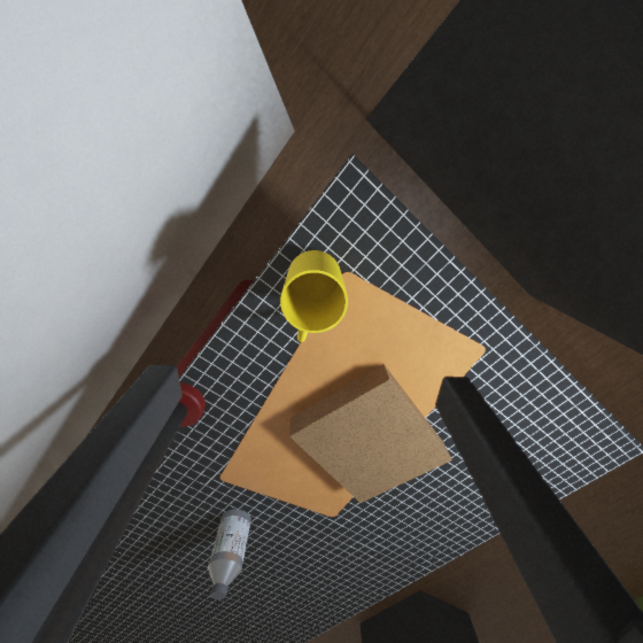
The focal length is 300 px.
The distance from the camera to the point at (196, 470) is 0.64 m.
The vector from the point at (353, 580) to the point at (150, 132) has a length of 1.107 m.
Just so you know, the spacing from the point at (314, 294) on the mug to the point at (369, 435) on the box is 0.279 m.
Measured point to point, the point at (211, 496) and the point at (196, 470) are 0.09 m apart.
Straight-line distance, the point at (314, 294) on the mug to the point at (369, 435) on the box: 0.279 m.
